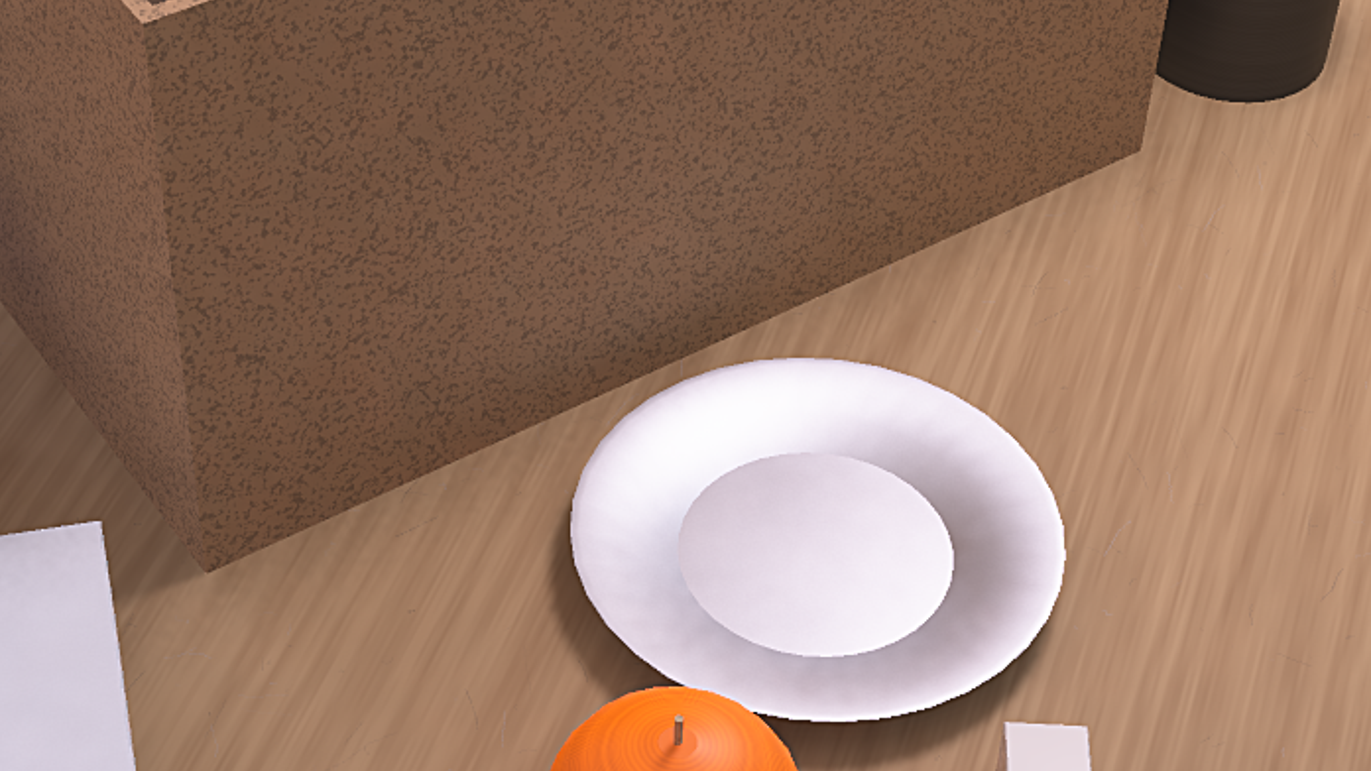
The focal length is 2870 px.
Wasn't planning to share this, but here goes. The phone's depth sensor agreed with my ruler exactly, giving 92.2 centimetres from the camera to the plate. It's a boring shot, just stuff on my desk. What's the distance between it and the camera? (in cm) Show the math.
Depth = 92.2 cm (your figure)
Answer: 92.2 cm
